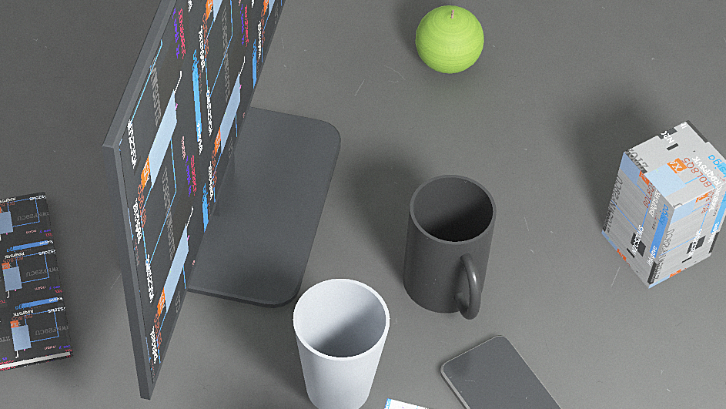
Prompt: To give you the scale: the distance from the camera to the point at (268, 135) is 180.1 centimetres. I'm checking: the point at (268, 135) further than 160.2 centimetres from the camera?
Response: yep

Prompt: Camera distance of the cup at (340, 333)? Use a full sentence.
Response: The distance from the camera to the cup at (340, 333) is 160.3 centimetres.

